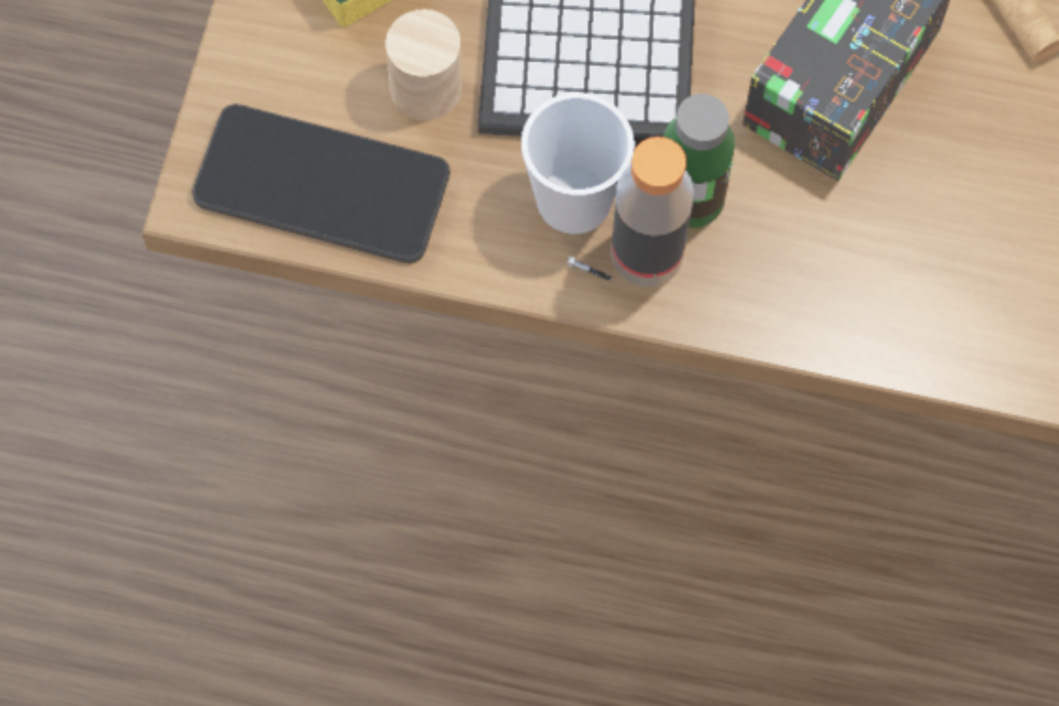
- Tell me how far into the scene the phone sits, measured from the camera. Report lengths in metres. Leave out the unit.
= 1.65
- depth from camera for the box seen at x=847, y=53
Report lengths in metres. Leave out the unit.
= 1.62
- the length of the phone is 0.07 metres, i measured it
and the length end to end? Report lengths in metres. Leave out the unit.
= 0.07
